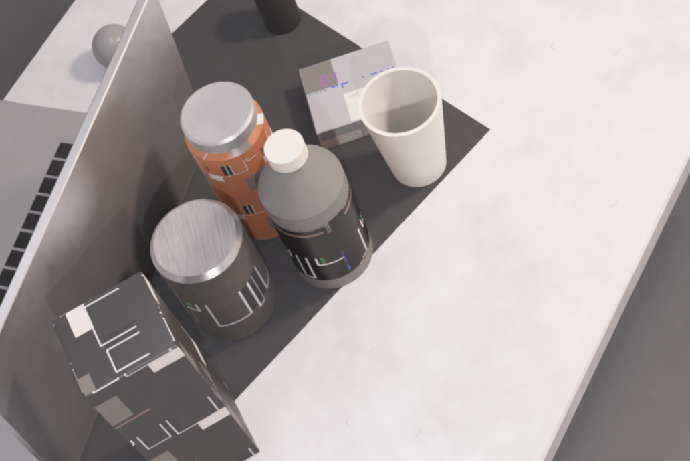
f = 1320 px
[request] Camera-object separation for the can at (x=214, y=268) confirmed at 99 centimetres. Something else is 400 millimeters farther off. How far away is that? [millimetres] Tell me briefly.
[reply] That comes to 1390 millimeters.
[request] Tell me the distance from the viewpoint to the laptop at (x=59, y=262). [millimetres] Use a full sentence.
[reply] The z-distance from the camera to the laptop at (x=59, y=262) is 943 millimeters.
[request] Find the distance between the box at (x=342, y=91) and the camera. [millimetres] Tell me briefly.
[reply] The box at (x=342, y=91) is at a depth of 1150 millimeters.
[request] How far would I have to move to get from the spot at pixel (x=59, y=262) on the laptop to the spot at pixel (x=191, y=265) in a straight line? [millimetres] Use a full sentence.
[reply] The spot at pixel (x=59, y=262) on the laptop and the spot at pixel (x=191, y=265) are 103 millimeters apart.
